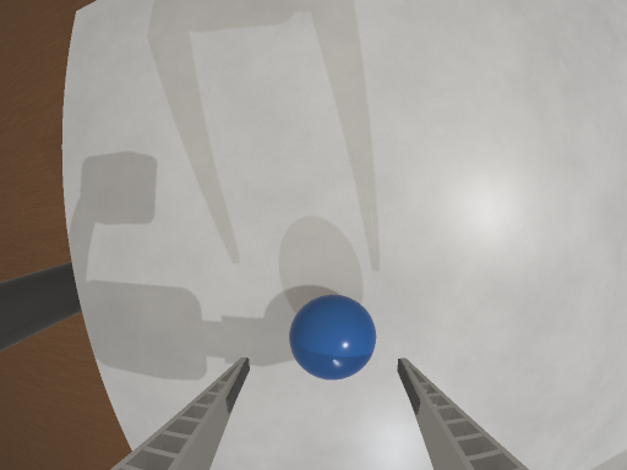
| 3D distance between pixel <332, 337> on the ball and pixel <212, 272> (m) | 0.081 |
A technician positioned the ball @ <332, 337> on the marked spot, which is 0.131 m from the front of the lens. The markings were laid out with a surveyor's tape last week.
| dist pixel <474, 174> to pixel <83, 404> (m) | 1.798 |
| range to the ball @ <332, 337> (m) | 0.131 |
